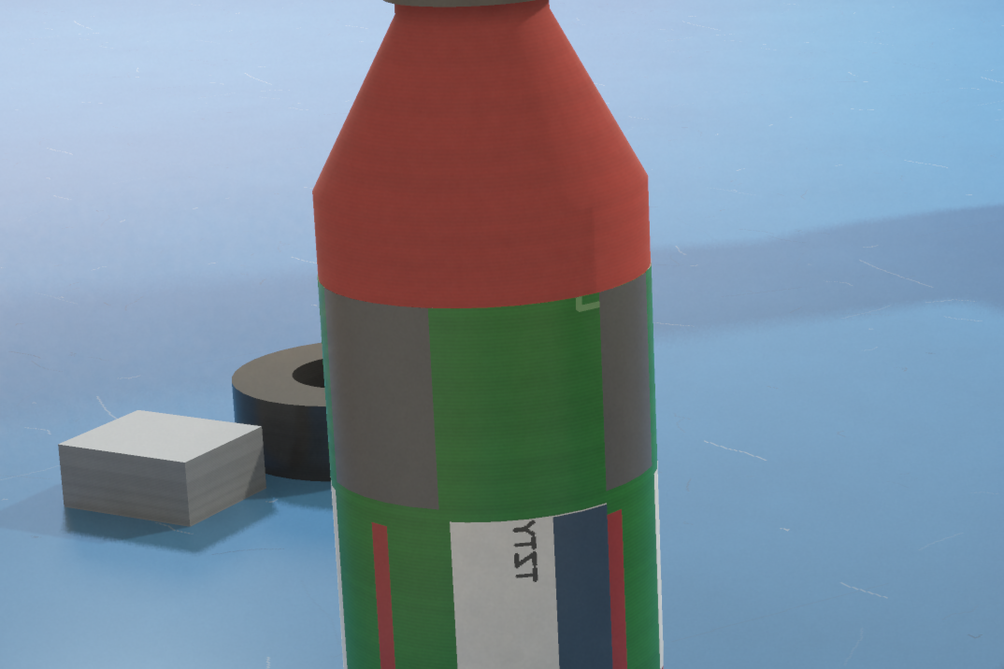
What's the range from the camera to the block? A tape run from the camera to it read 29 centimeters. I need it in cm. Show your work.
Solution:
Depth ≈ 29.0 cm (given)
Answer: 29.0 cm
